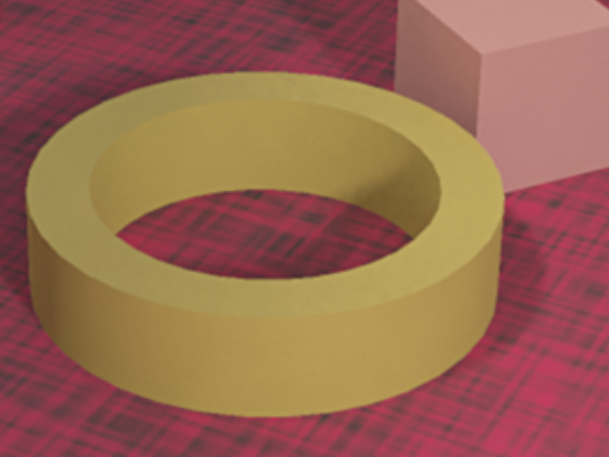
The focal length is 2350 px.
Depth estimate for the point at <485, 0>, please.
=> That's 55.1 cm.
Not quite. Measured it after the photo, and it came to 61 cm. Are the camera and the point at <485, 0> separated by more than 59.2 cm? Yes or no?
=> Yes.
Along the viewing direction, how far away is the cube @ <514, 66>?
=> 59.1 cm from the camera.
